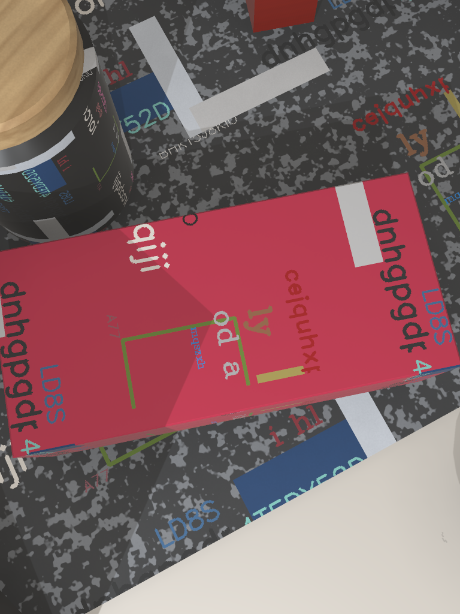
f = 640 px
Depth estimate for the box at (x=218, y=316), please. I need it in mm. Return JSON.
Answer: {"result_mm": 264}
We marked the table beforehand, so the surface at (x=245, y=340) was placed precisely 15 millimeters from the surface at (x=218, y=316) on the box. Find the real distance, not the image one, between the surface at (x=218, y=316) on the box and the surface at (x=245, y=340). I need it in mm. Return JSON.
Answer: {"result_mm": 15}
